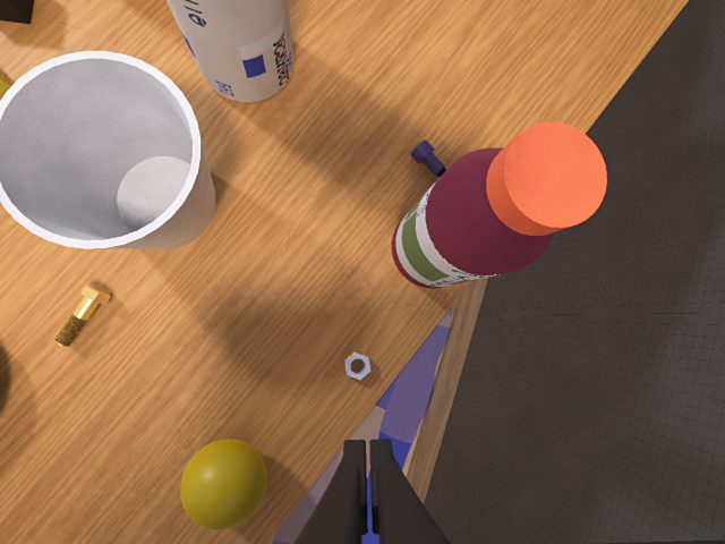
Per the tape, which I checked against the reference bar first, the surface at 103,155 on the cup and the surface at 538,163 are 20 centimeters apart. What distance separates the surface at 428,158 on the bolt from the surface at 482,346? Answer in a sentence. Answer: The vector from the surface at 428,158 on the bolt to the surface at 482,346 has a length of 75.5 centimeters.
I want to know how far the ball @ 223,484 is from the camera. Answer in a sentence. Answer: The camera is separated from the ball @ 223,484 by 19.5 centimeters.
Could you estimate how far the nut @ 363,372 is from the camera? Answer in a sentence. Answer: The range from the camera to the nut @ 363,372 is 23.7 centimeters.
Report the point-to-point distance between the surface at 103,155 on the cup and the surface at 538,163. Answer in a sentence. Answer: The segment joining the surface at 103,155 on the cup and the surface at 538,163 has a length of 20 centimeters.
